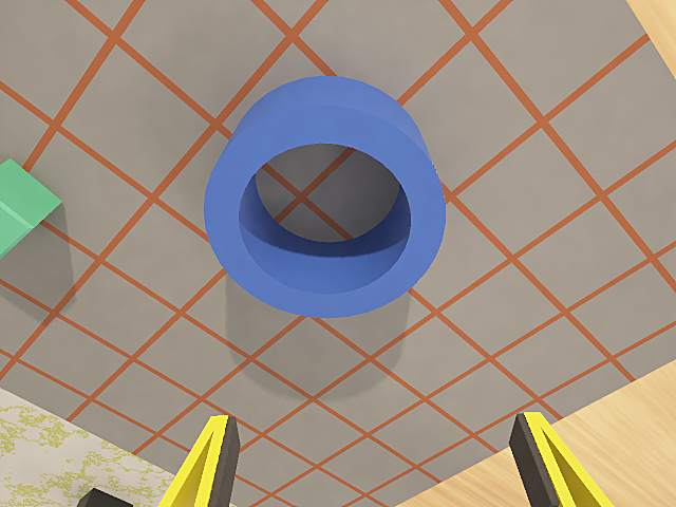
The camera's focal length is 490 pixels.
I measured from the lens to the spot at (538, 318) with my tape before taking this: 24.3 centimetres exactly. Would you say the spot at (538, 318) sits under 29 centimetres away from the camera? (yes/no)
yes
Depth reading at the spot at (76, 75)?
It's 18.2 centimetres away.
